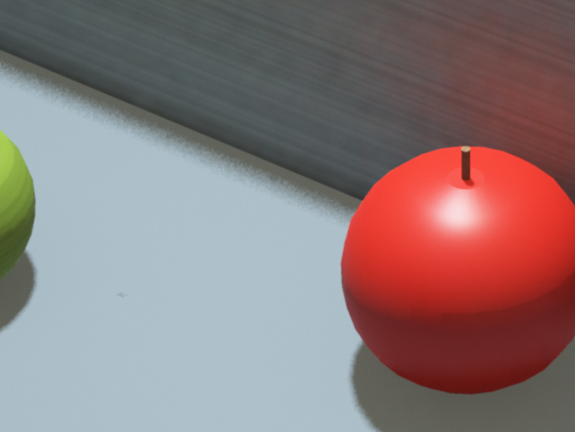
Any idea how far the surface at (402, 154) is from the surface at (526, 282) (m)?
approximately 0.103 m
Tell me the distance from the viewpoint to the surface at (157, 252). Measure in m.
approximately 0.828 m
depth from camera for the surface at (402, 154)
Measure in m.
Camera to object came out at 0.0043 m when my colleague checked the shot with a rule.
0.0043 m can't be right. It looks like about 0.82 m.
